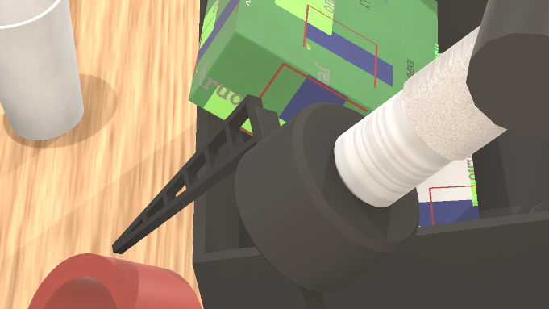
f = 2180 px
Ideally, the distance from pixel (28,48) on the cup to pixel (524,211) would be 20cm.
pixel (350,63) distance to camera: 135cm
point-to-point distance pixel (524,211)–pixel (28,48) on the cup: 36cm
